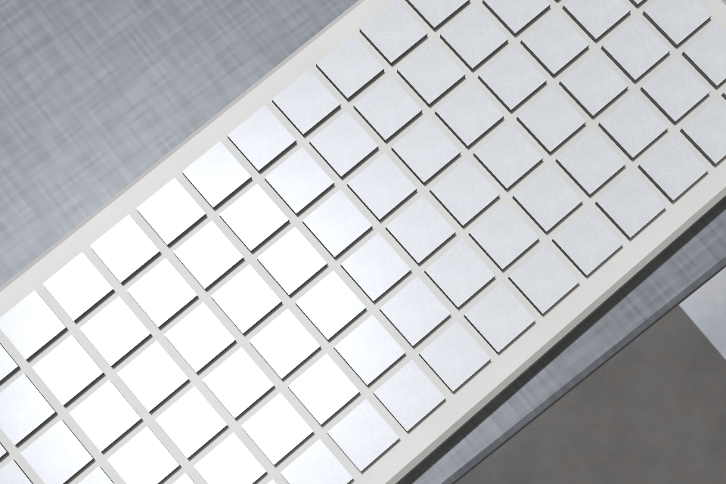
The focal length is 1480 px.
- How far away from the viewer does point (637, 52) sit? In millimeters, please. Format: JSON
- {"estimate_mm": 489}
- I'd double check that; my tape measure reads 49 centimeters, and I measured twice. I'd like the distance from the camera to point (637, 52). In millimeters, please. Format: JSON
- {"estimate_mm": 490}
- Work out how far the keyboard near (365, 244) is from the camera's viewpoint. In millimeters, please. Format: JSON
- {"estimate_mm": 474}
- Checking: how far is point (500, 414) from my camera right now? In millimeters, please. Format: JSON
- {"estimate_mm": 478}
